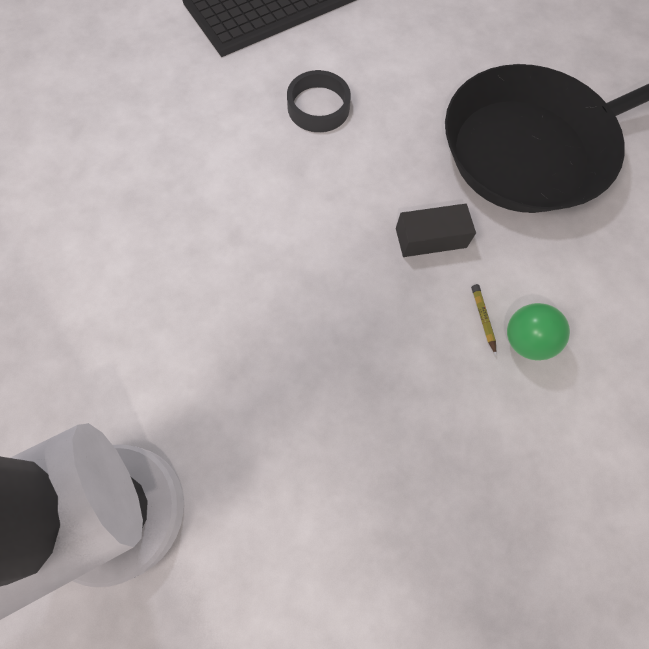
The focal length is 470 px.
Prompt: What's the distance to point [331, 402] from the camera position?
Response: 55.1 centimeters

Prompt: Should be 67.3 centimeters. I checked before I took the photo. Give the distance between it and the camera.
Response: 67.3 centimeters

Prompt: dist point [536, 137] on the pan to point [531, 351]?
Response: 41.9 centimeters

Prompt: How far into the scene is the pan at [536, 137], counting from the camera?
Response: 83.3 centimeters

